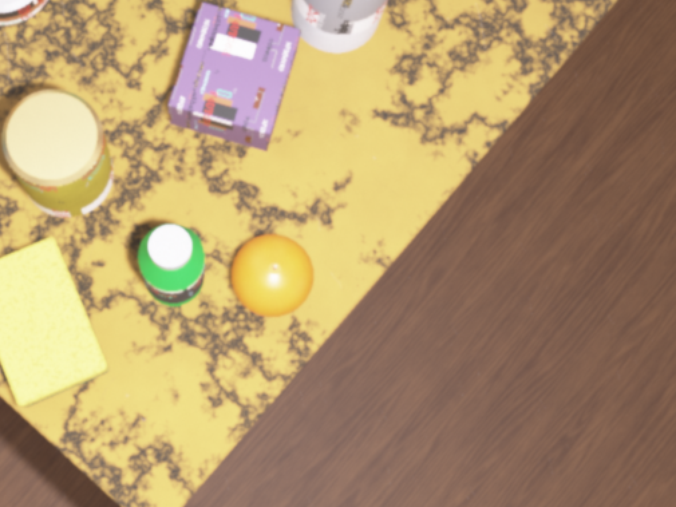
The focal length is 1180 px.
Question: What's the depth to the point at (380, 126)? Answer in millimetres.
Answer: 981 mm.

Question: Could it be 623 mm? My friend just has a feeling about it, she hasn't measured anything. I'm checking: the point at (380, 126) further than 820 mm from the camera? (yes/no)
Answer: Yes.

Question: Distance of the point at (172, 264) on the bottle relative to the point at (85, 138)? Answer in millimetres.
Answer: 116 mm.

